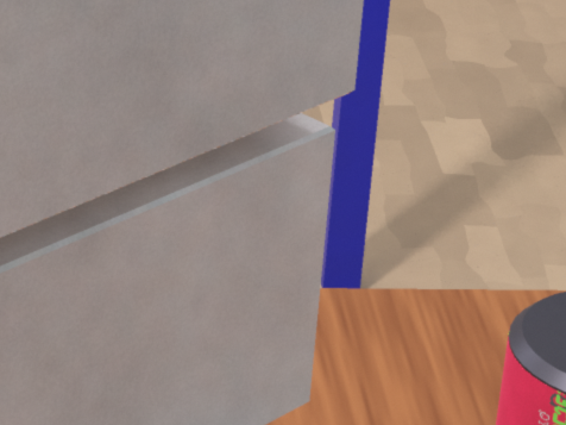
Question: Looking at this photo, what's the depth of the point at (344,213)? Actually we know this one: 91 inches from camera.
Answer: 91 inches

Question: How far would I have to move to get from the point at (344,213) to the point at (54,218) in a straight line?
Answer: 70.7 inches

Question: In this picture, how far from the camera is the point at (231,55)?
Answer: 20.5 inches

